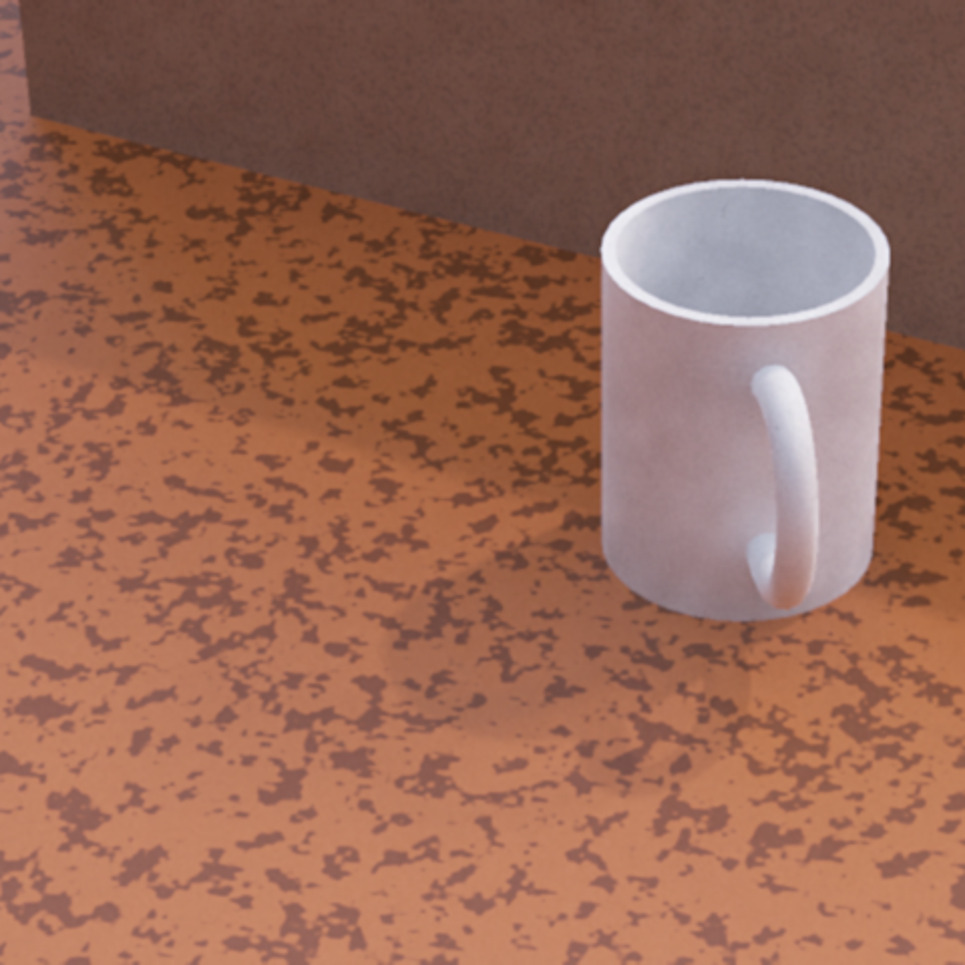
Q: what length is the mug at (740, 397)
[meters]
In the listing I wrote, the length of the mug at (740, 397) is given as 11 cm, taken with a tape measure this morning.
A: 0.11 meters.
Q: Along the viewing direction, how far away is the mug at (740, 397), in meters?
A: Around 0.797 meters.
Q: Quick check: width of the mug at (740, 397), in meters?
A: Around 0.068 meters.
